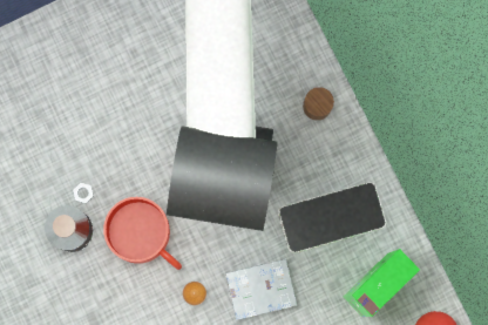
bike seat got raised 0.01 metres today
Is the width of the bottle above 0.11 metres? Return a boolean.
False
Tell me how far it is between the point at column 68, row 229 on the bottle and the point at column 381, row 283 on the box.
0.42 metres.
